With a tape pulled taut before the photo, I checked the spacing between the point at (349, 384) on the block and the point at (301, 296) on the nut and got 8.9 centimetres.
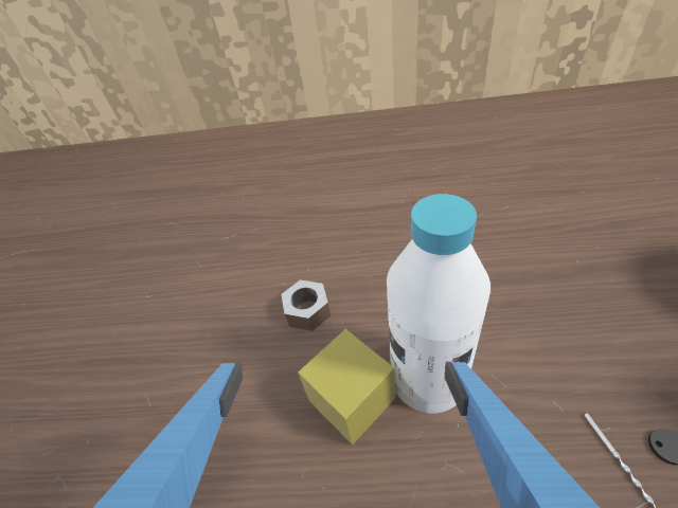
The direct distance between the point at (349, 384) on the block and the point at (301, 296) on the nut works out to 8.9 centimetres.
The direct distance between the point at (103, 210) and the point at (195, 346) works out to 20.6 centimetres.
